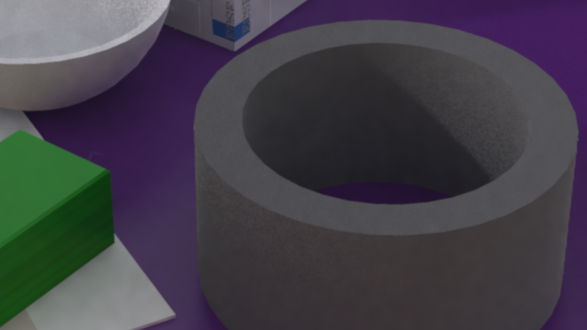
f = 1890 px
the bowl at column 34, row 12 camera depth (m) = 0.617
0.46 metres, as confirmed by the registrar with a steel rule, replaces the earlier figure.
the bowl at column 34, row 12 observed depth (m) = 0.46
